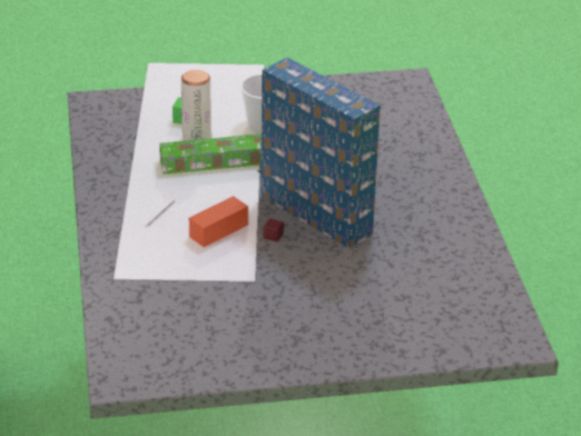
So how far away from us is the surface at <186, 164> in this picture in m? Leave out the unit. 2.7
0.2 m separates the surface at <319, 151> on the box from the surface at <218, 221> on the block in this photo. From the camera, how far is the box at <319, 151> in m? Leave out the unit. 2.4
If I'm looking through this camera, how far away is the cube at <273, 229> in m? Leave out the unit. 2.5
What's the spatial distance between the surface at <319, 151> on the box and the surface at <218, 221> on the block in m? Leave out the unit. 0.2
